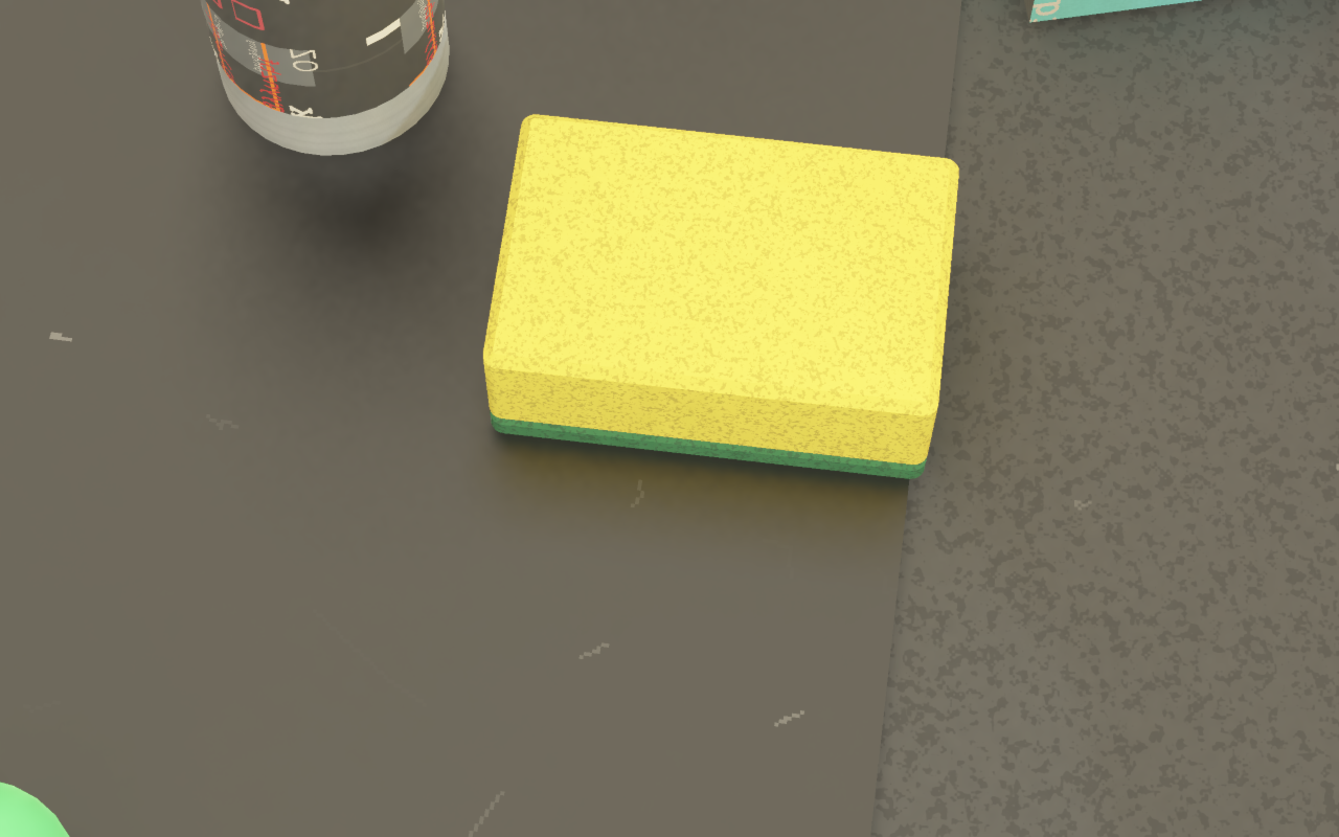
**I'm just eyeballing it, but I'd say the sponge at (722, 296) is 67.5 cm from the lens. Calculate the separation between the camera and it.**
about 53.1 cm

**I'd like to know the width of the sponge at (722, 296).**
about 8.6 cm

